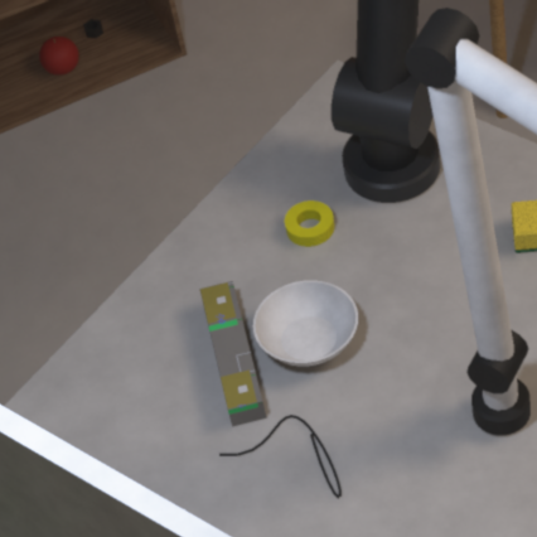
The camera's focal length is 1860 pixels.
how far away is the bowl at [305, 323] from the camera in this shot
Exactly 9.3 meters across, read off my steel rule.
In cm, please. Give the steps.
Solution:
9.3 meters can't be right, so I'll go by the picture.
True size ~ 12.1 cm
Opposite edges: (272, 356), (339, 288)
Size in the image = sqrt((339 - 272)**2 + (356 - 288)**2) = 95 px
Depth = focal length * true size / size in the image = 1860 * 12.1 / 95 = 236.9 cm
